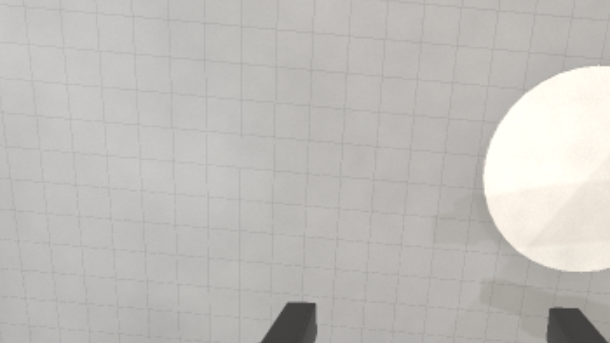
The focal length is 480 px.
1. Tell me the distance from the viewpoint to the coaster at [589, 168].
18.2 cm
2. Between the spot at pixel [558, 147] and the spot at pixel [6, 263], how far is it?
25.6 cm
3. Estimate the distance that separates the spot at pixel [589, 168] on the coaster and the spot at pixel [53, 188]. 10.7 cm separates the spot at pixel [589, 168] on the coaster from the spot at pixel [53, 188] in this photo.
10.7 cm
